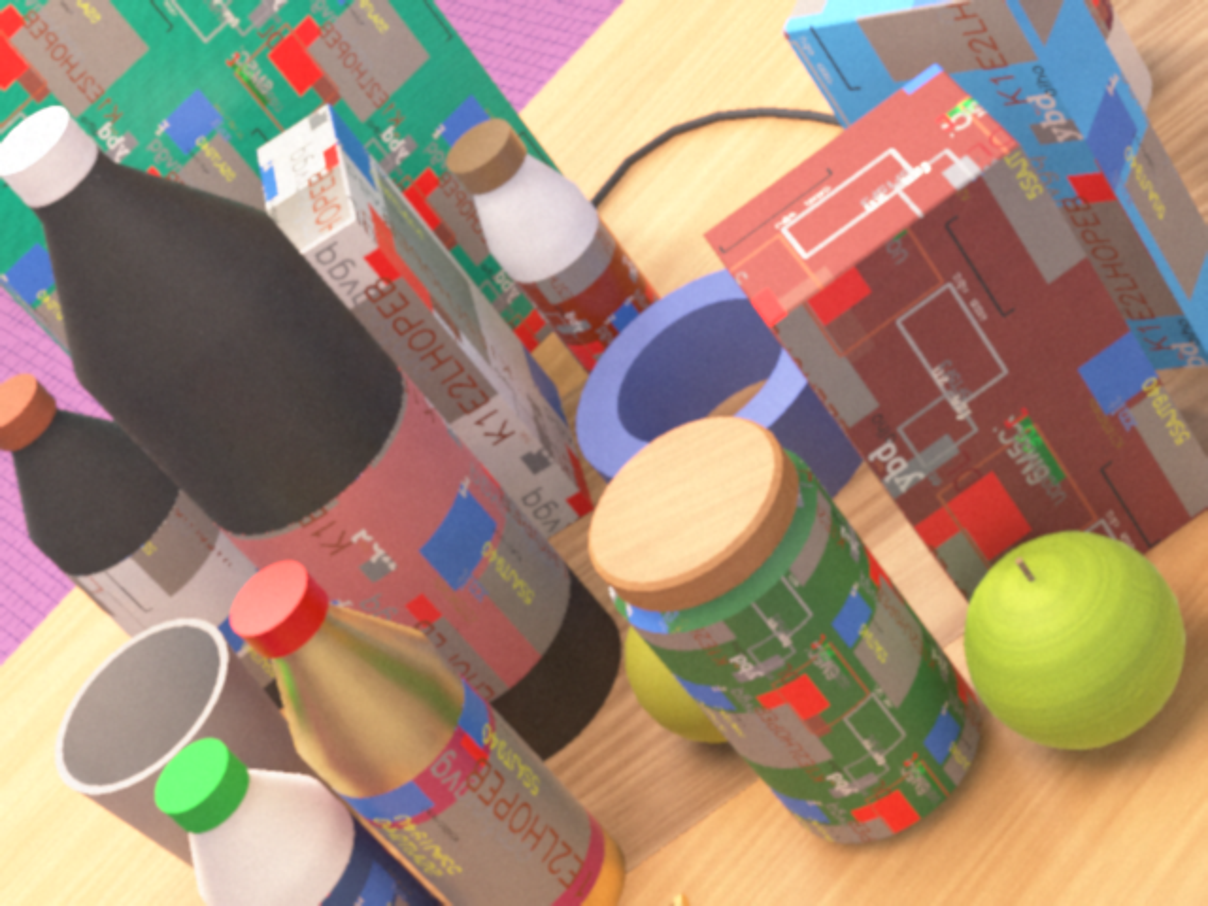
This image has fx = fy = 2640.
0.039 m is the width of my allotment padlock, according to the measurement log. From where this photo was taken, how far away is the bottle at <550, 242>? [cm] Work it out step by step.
Actual span ~ 4.3 cm
Opposite edges: (507, 269), (590, 204)
Span in pixels = sqrt((590 - 507)**2 + (269 - 204)**2) = 105 px
Distance = focal length * actual span / span in pixels = 2640 * 4.3 / 105 = 108.1 cm
